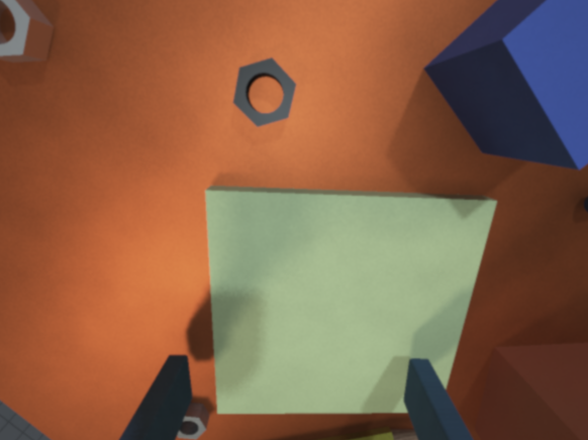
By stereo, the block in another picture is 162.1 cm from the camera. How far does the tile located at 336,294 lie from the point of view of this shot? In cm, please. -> The depth at the tile located at 336,294 is 10.6 cm.
